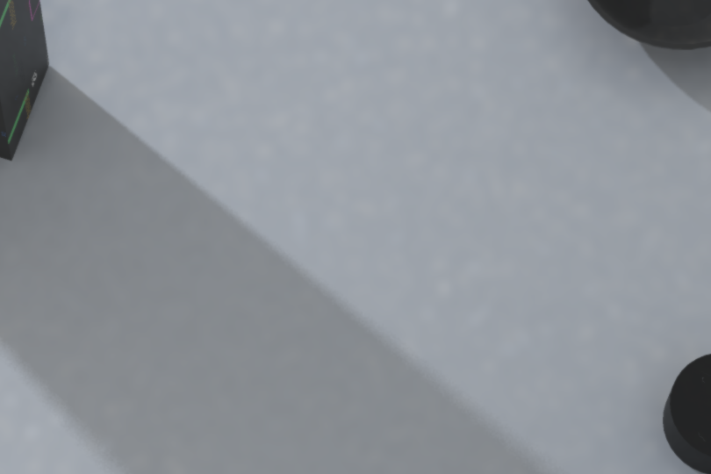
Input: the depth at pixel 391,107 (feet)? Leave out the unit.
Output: 5.2
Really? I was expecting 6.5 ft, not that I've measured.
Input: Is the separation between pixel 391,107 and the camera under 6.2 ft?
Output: Yes
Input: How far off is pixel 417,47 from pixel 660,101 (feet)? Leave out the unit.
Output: 0.4
